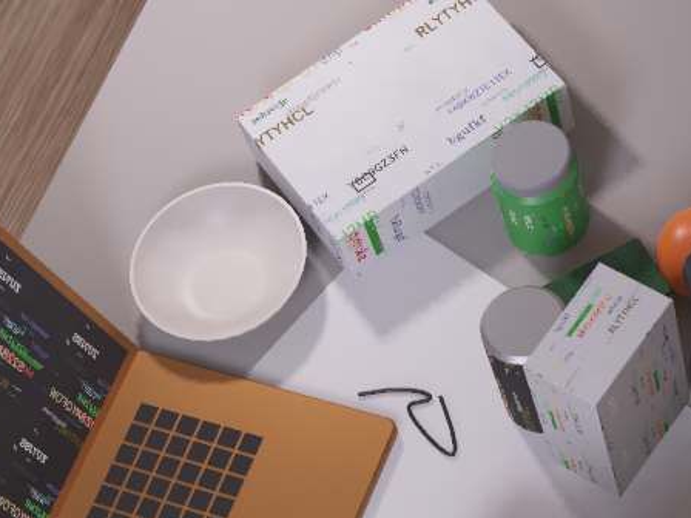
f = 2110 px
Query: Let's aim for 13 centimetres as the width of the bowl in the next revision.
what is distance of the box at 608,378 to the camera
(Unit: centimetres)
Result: 147
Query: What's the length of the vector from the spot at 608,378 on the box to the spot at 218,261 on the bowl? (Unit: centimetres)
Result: 43
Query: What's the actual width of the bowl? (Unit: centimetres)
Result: 14
